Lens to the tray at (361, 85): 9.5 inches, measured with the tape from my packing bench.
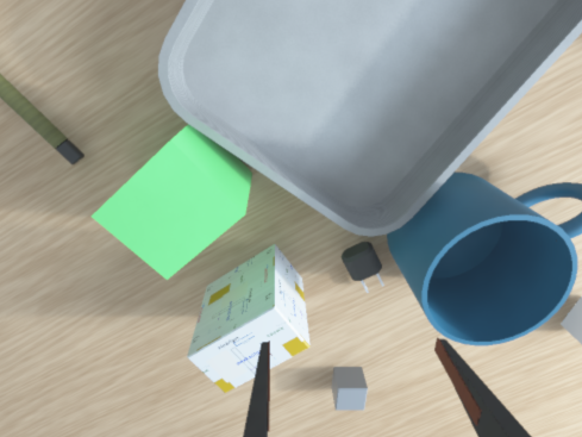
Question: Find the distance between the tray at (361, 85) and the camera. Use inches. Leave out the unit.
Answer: 9.5

